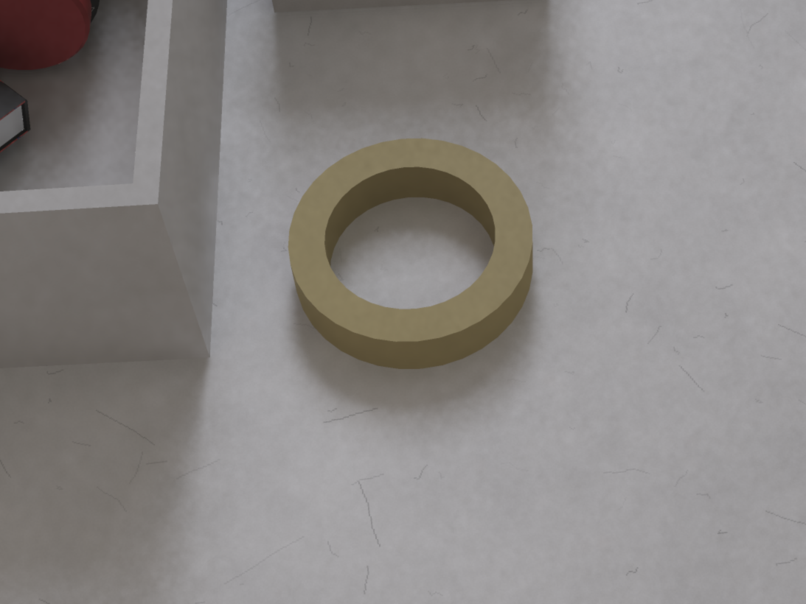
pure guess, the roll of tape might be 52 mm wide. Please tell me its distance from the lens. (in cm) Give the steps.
Real size ≈ 10.7 cm
Opposite edges: (289, 253), (532, 253)
Size in the image = 532 − 289 = 243 px
Focal length ≈ 1640 px
Distance = focal length × real size ÷ size in the image = 1640 × 10.7 ÷ 243 = 72.2 cm
